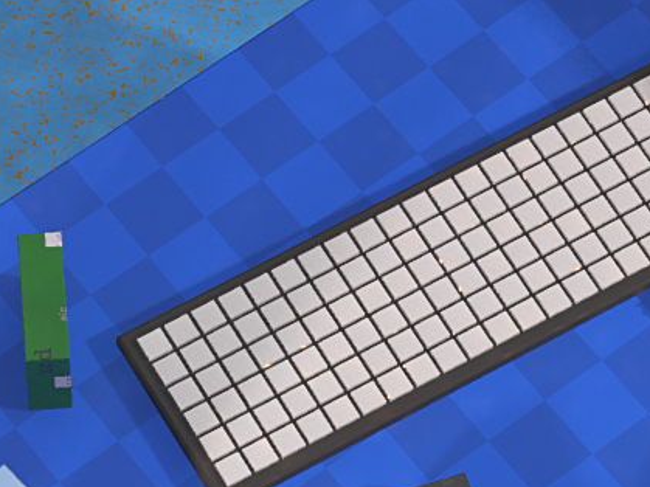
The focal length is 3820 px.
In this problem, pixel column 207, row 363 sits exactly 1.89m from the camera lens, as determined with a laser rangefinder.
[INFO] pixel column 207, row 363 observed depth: 1.89m
